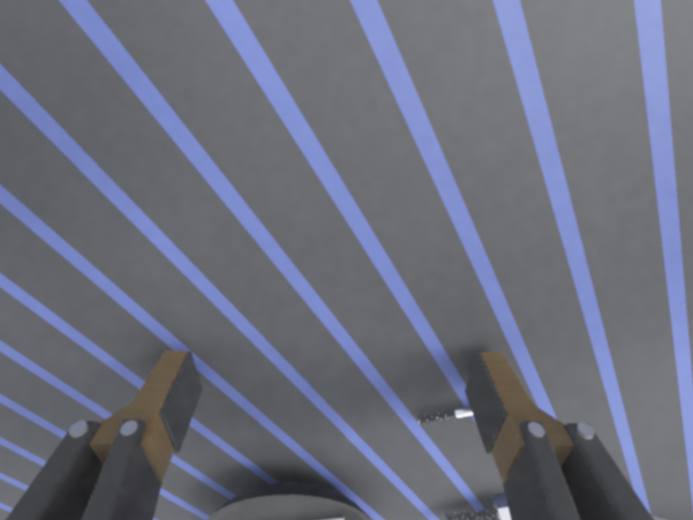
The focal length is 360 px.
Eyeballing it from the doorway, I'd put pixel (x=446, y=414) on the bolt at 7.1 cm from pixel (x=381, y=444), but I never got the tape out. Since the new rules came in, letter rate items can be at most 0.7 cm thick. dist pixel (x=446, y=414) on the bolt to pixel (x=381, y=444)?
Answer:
4 cm
